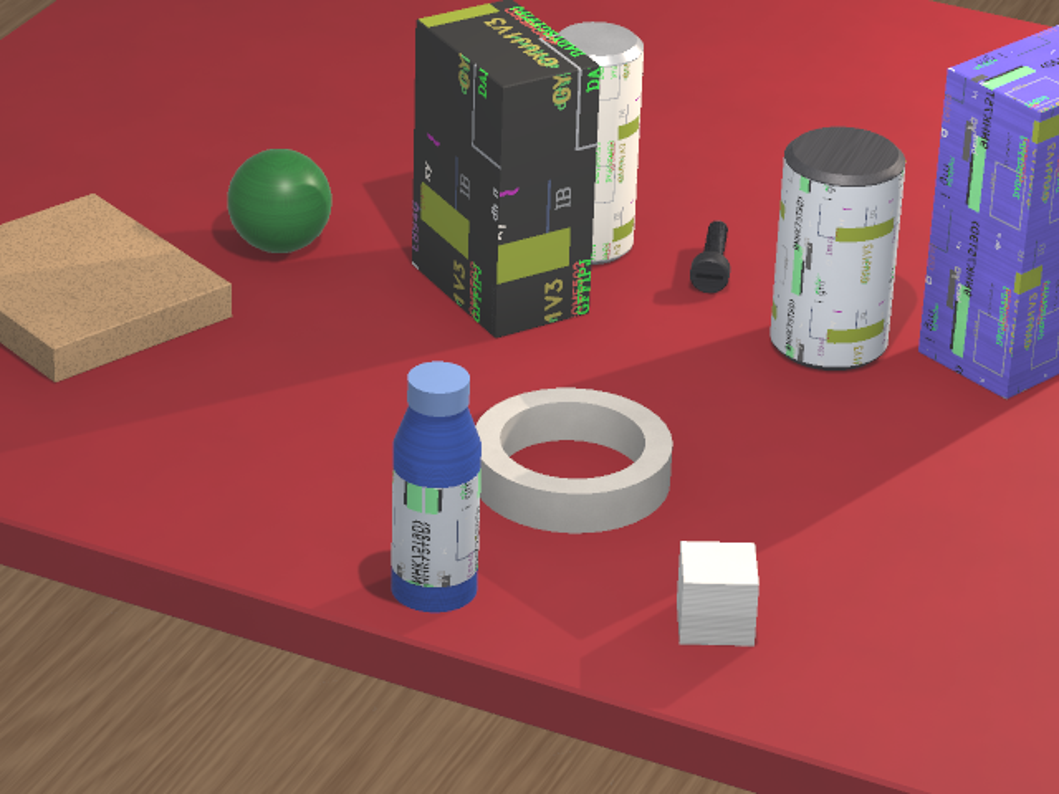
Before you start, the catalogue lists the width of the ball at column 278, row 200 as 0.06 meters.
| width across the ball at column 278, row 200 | 0.06 meters. |
